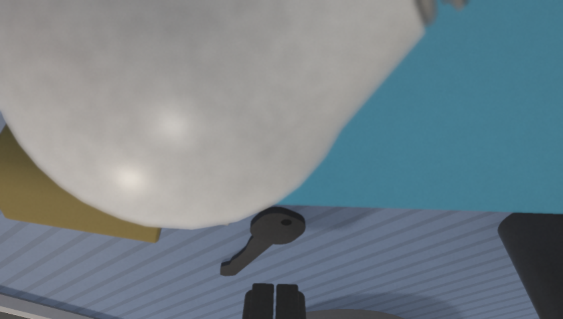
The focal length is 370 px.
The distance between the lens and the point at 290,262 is 16.2 centimetres.
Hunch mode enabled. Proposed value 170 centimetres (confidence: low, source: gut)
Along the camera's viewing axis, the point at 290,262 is 16.2 centimetres out.
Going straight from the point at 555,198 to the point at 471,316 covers 17.3 centimetres.
